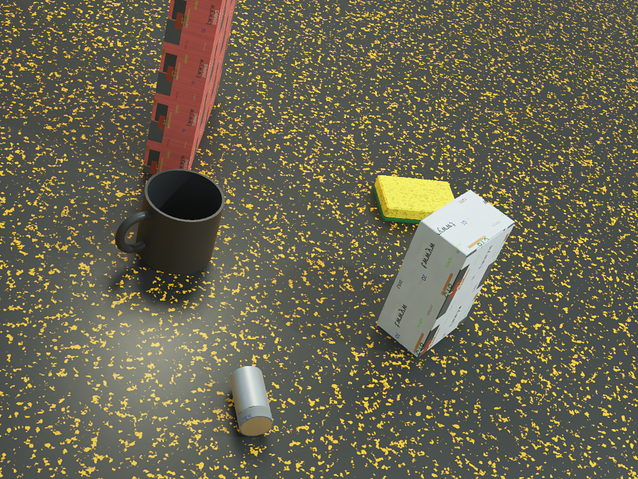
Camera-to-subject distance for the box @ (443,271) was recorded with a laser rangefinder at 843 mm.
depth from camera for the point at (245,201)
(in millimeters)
1013 mm

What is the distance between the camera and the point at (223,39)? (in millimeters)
1008 mm

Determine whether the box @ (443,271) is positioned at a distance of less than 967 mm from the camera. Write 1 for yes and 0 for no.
1

